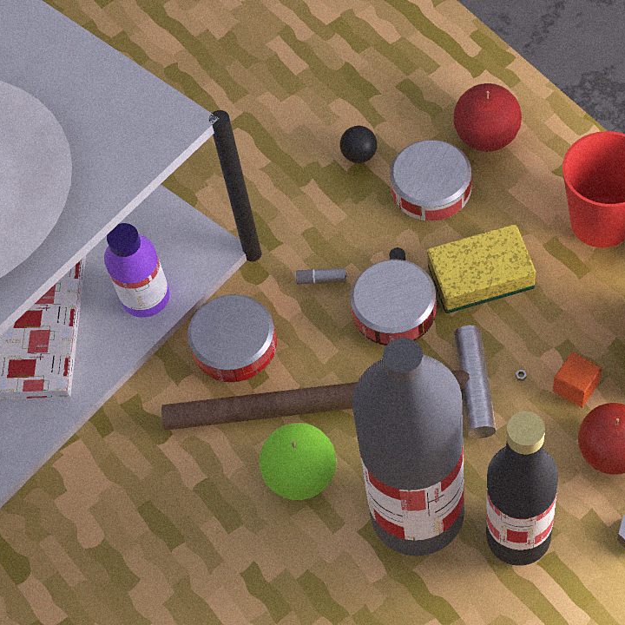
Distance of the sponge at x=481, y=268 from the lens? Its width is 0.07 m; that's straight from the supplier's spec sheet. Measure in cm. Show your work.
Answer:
True size ≈ 7.0 cm, as given
Edges: (472, 236), (491, 300)
Apparent size = √((491 - 472)² + (300 - 236)²) = 67 px
Focal length ≈ 1480 px
Distance = focal length × true size / apparent size = 1480 × 7.0 / 67 = 154.6 cm
